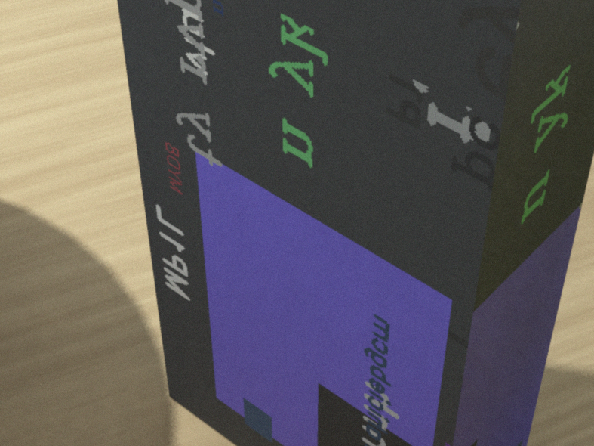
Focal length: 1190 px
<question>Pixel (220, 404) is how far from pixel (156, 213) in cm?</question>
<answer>5.8</answer>
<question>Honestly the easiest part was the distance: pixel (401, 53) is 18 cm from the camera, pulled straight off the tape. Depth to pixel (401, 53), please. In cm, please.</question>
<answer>18</answer>
